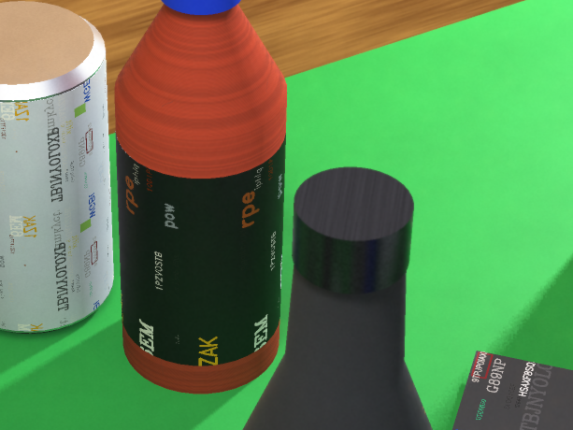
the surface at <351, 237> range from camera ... 46.7 cm.
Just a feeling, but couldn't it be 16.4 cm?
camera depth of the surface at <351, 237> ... 46.7 cm.
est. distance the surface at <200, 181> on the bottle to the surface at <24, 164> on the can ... 7.5 cm.
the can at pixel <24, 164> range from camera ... 72.4 cm.
